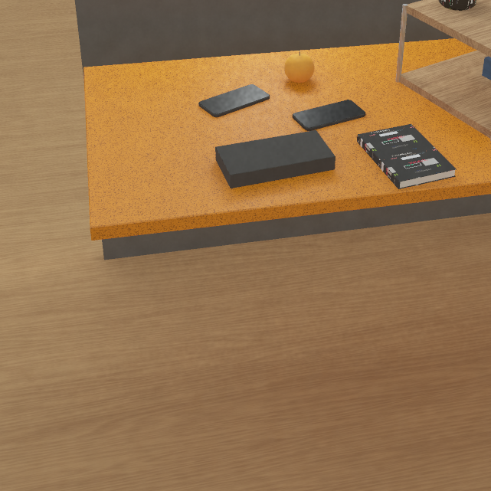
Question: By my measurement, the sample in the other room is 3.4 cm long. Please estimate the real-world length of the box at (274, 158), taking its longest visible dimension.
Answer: Roughly 21 cm.

